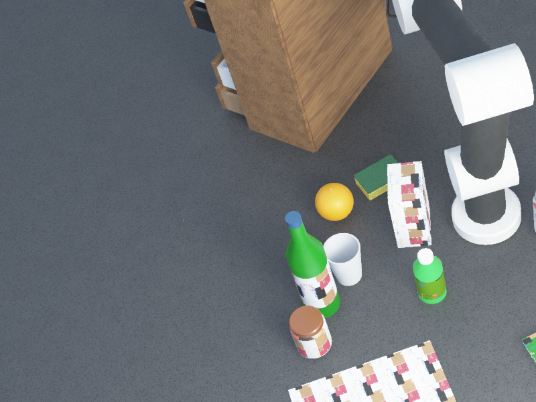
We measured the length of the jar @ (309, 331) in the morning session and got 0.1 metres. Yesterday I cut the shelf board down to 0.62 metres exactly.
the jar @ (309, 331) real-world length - 0.1 metres
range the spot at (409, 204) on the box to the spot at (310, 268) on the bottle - 0.2 metres
